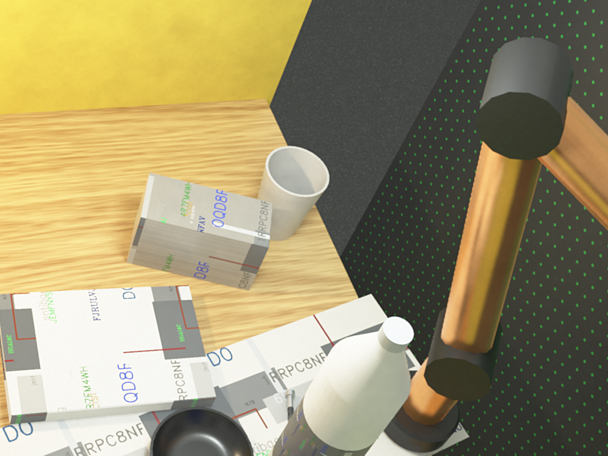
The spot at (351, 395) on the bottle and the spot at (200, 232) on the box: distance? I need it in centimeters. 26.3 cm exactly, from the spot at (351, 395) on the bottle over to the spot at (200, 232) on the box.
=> 26.3 cm
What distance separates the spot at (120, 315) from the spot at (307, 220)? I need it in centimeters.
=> 24.5 cm
